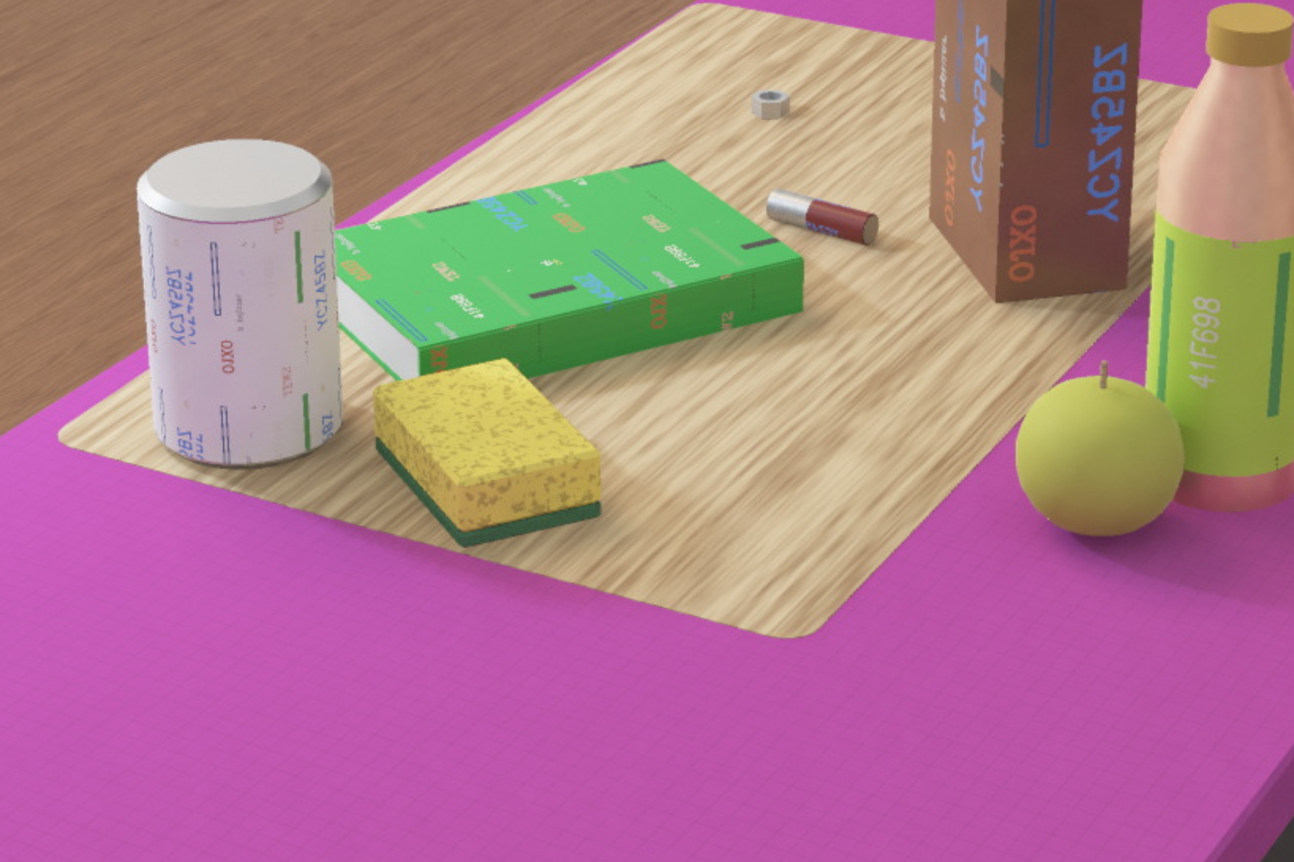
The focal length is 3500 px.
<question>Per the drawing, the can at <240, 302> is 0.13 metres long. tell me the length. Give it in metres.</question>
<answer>It's 0.13 metres.</answer>
